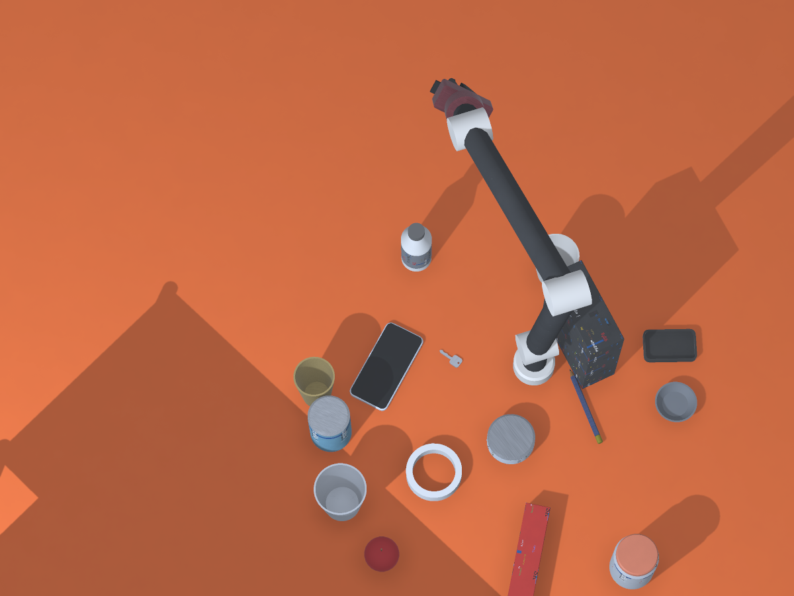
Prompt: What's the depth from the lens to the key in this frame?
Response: 3.82 m

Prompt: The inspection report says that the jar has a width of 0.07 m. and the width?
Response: 0.07 m

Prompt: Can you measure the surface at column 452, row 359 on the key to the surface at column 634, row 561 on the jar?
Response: 0.48 m

